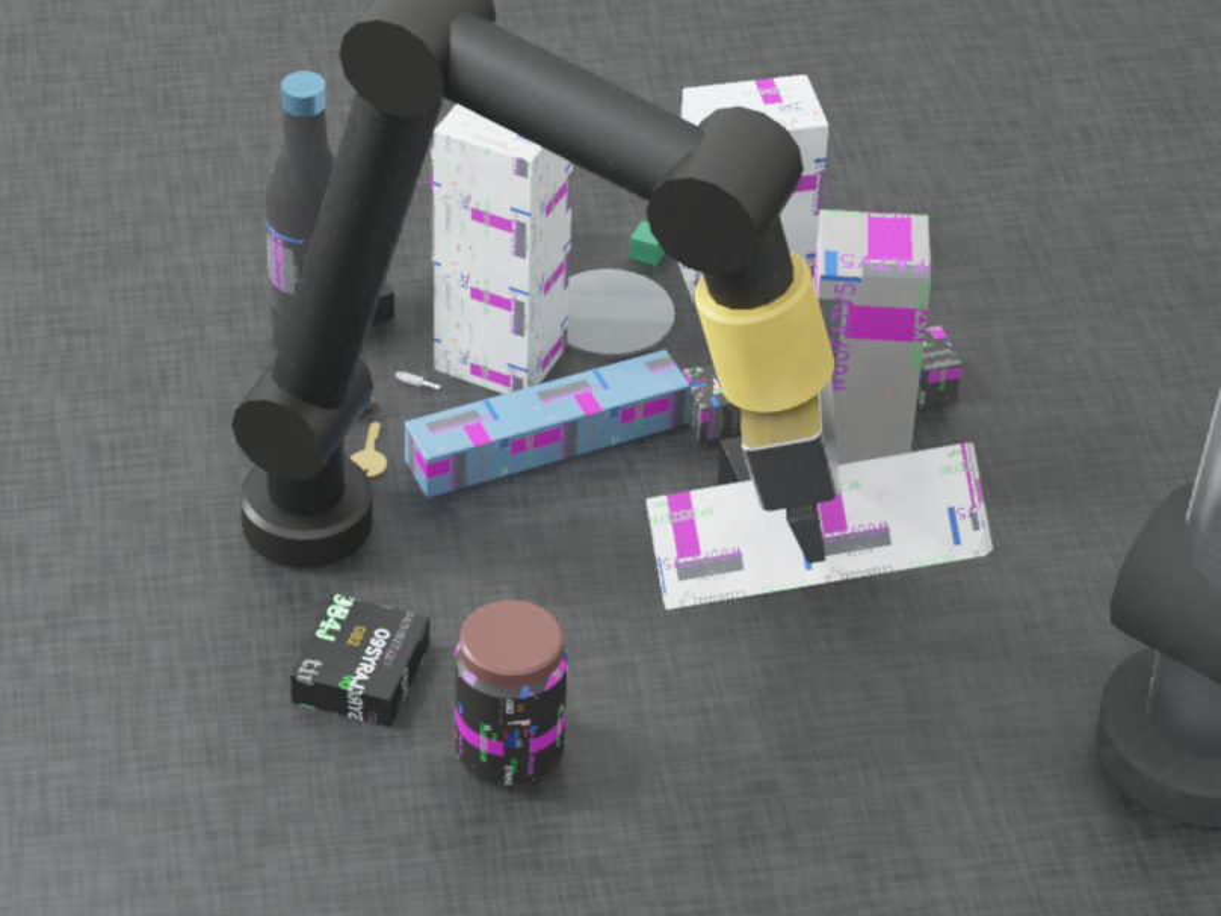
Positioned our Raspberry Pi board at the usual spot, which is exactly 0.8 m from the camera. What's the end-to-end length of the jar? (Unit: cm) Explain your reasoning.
Depth ≈ 219.2 cm
Edge pixels: (511, 600), (511, 783)
Size in the image = 783 − 600 = 183 px
Focal length ≈ 3460 px
True size = depth × size in the image ÷ focal length = 219.2 × 183 ÷ 3460 = 11.6 cm
